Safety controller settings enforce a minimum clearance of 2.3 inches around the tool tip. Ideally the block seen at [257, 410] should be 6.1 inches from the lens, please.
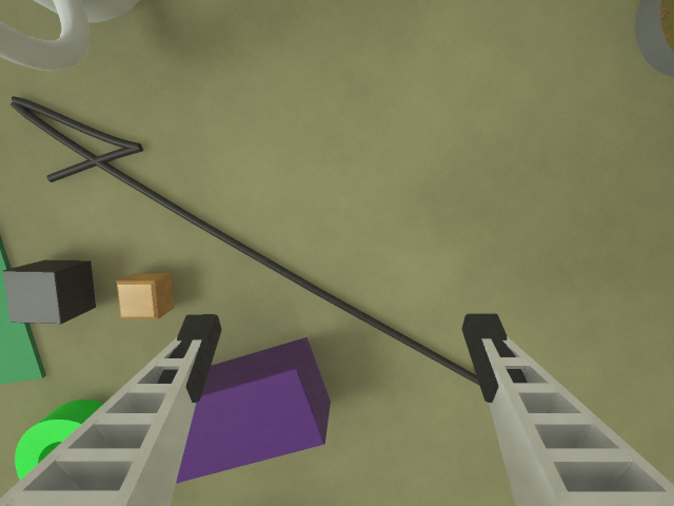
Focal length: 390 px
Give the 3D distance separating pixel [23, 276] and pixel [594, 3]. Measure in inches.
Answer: About 11.2 inches.
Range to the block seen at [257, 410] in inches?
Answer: That's 7 inches.
